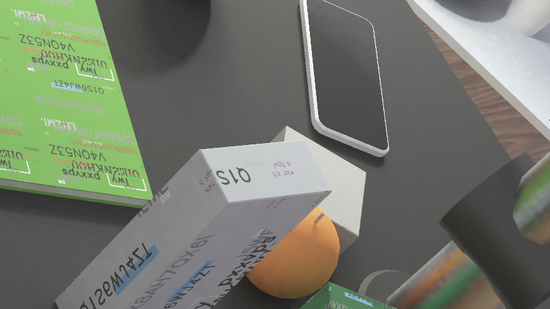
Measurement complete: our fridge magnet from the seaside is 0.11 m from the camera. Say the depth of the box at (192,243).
1.53 m
